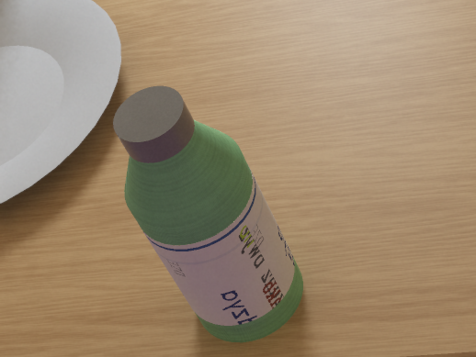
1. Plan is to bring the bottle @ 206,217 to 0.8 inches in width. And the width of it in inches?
2
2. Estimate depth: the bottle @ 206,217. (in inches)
19.5
